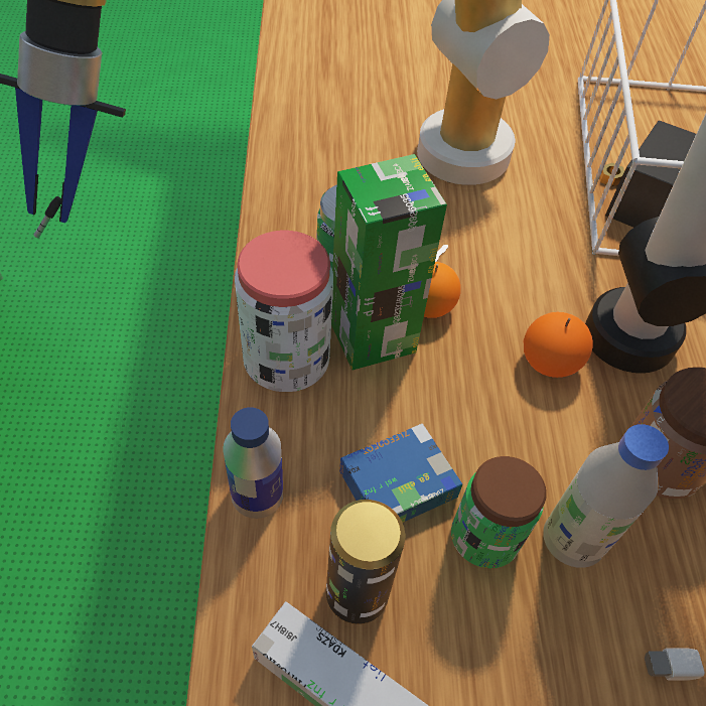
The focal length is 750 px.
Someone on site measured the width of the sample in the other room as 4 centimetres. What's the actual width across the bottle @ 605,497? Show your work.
Distance from the camera ≈ 57.2 cm
Endpoints: (579, 469), (636, 519)
Size in the image = √((636 - 579)² + (519 - 469)²) = 76 px
Real size = distance from the camera × size in the image / focal length = 57.2 × 76 / 750 = 5.8 cm
